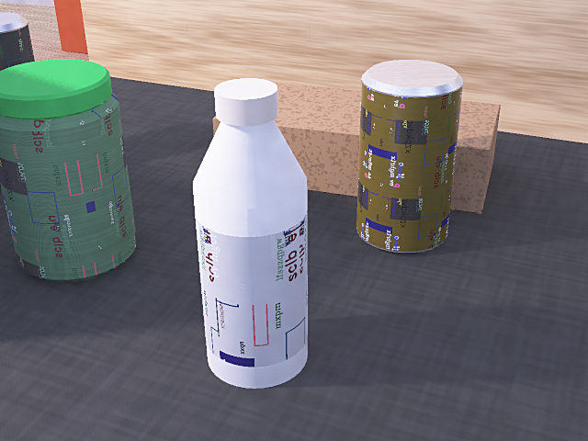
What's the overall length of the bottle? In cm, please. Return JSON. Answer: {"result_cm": 16.5}
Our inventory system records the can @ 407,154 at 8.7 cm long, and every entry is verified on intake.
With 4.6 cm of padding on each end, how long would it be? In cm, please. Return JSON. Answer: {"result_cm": 17.9}
